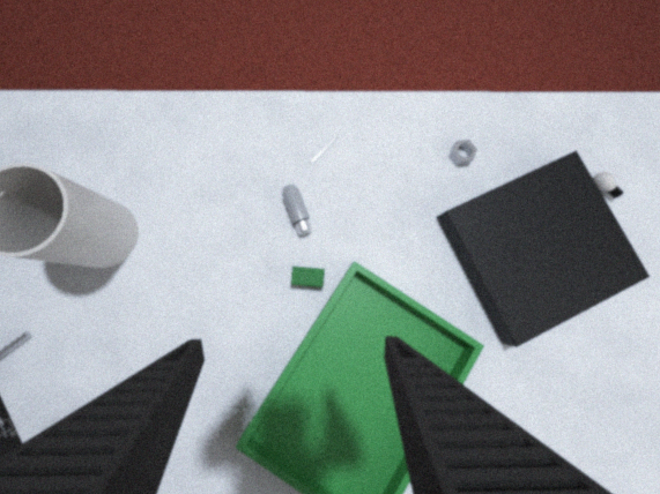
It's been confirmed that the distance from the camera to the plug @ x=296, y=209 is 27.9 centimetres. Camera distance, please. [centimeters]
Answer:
27.9
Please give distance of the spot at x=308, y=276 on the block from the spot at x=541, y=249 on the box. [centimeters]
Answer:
18.9
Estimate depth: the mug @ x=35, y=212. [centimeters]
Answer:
23.9
